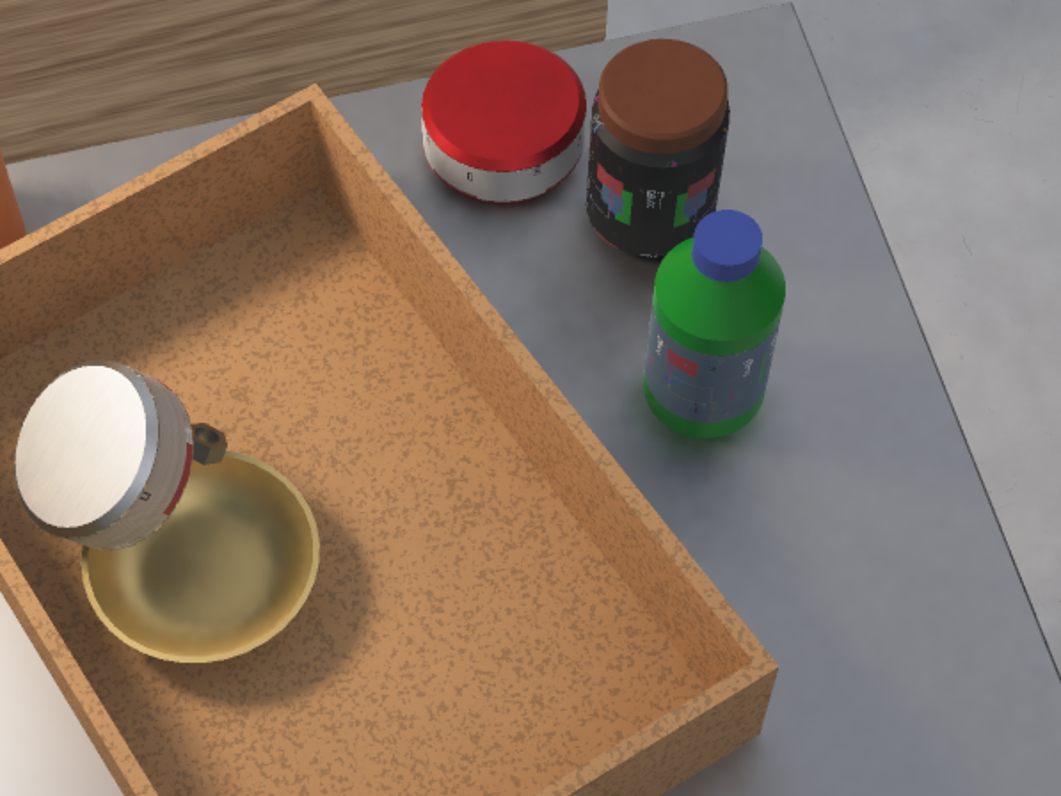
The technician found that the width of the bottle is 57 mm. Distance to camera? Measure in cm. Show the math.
True size ≈ 5.7 cm (your figure)
Opposite edges: (651, 311), (774, 335)
Size in the image = √((774 − 651)² + (335 − 311)²) = 125 px
Focal length ≈ 2200 px
Depth = focal length × true size ÷ size in the image = 2200 × 5.7 ÷ 125 = 100.3 cm
